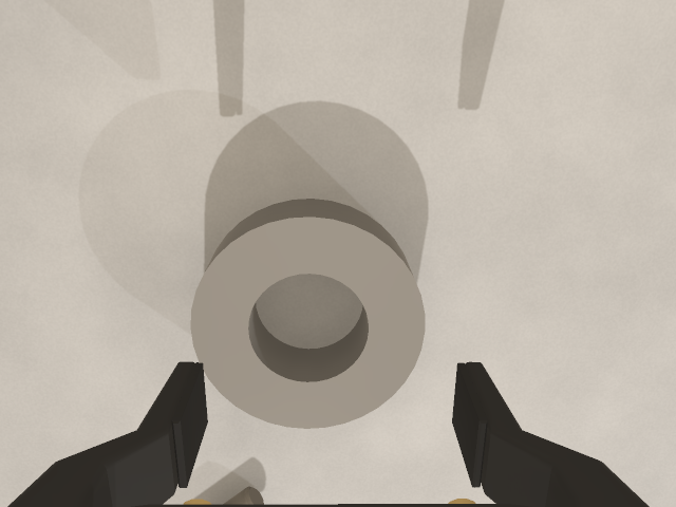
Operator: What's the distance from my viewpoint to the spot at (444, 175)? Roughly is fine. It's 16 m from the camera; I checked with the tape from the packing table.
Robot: Roughly 16 cm. The 16 m figure must have the wrong number or unit.
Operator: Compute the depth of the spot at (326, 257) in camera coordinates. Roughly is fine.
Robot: About 15 cm.
